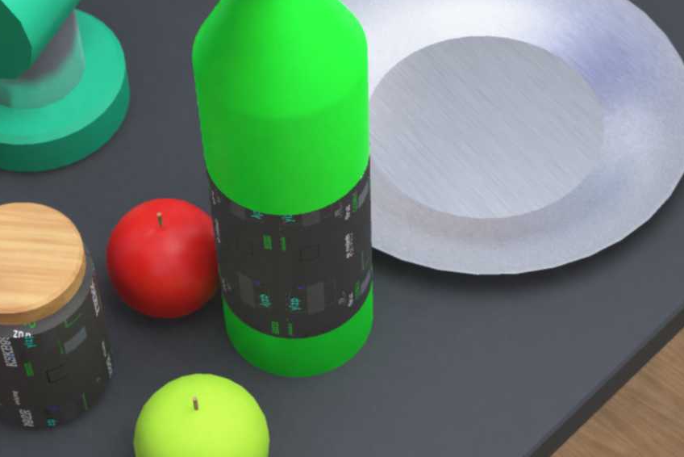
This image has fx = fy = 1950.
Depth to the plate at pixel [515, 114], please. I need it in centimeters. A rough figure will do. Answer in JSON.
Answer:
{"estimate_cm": 124}
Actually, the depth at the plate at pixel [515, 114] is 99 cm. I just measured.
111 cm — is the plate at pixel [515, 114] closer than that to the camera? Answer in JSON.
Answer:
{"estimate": true}
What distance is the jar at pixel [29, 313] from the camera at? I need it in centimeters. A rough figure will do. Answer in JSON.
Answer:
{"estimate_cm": 82}
